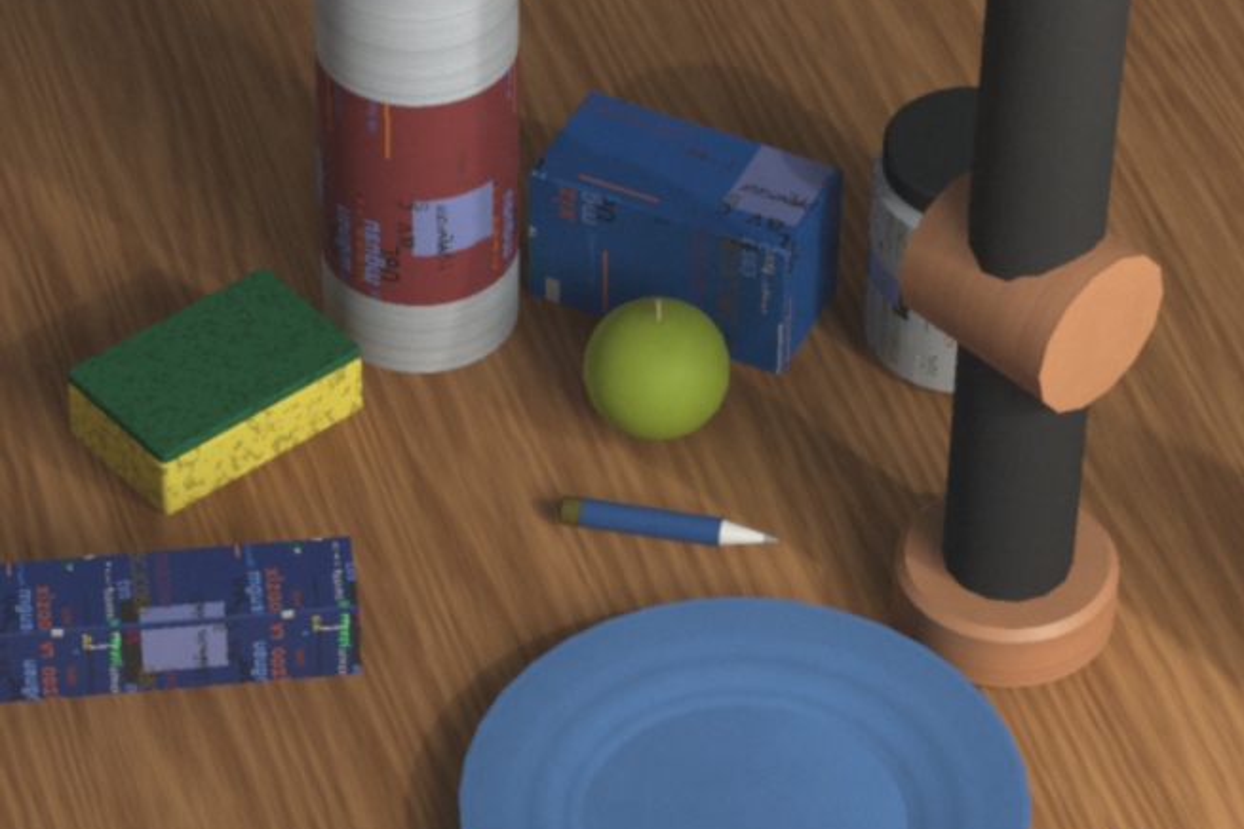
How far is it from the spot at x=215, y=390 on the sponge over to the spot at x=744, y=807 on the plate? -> 0.31 m
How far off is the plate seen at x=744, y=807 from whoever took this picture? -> 2.28 m
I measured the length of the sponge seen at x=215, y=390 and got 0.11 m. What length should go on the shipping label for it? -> 0.11 m
